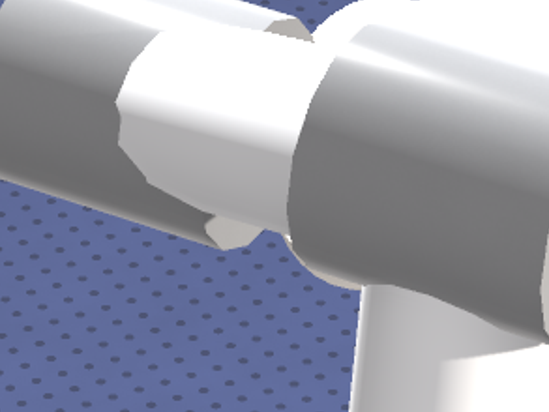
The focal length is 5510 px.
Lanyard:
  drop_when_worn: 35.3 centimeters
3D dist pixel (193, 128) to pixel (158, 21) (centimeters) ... 3.8
